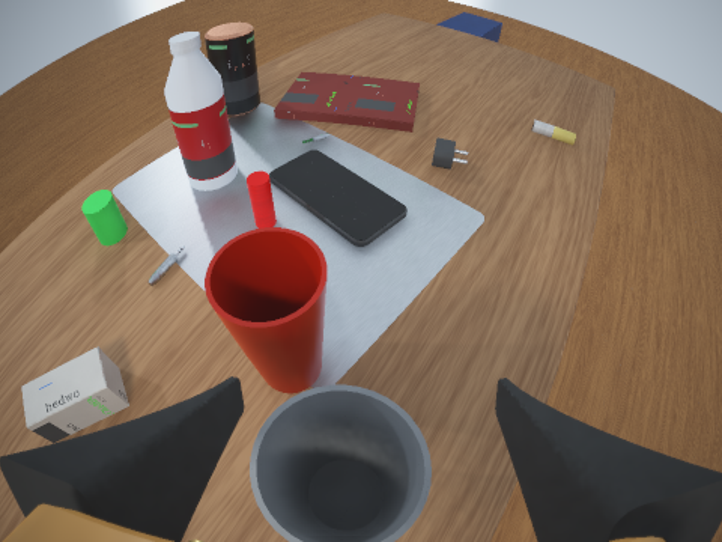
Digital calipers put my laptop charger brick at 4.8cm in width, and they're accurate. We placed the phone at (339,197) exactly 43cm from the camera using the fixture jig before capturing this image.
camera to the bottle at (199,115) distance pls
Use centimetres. 37.2cm from the camera.
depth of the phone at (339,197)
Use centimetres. Depth: 43cm.
